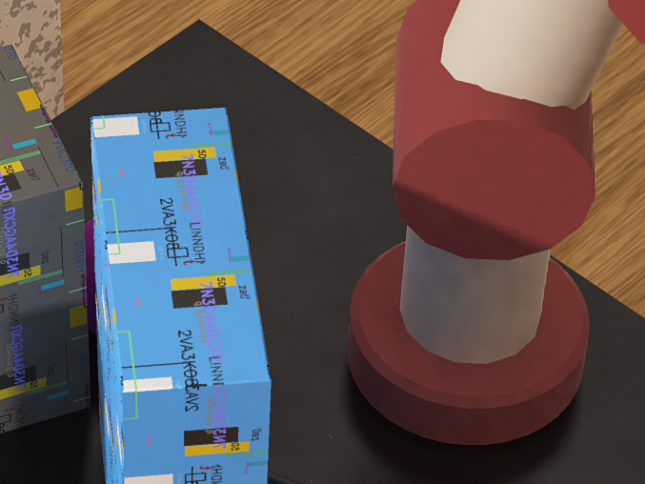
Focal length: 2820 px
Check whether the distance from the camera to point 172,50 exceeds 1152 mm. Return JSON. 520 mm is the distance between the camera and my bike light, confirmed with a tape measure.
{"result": true}

